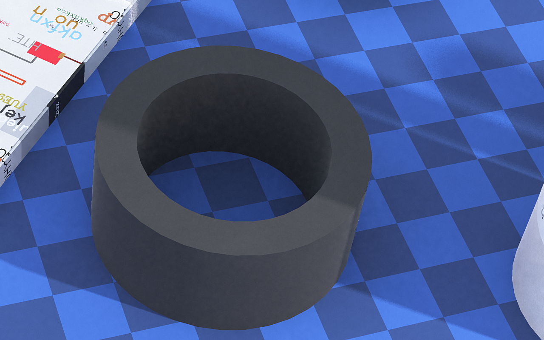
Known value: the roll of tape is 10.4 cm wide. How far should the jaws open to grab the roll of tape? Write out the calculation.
Physical size = 10.4 cm (from the question)
There's nothing to calculate: the width is 10.4 cm.
